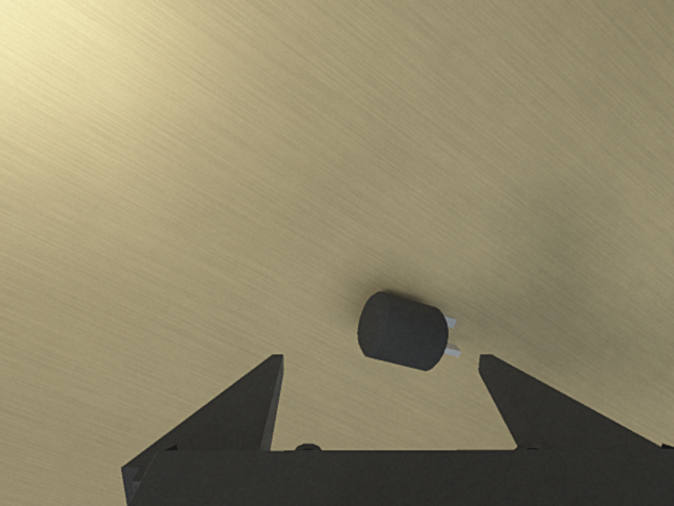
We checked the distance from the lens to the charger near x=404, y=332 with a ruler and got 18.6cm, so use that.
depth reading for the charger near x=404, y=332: 18.6cm
